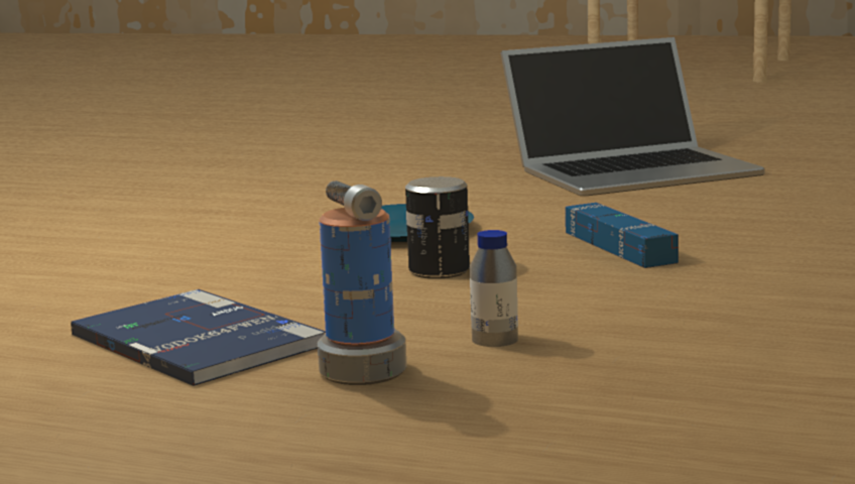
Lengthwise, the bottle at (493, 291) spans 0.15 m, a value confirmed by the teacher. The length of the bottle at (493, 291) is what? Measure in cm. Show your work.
True span = 15.0 cm (from the question)
There's nothing to calculate: the length is 15.0 cm.
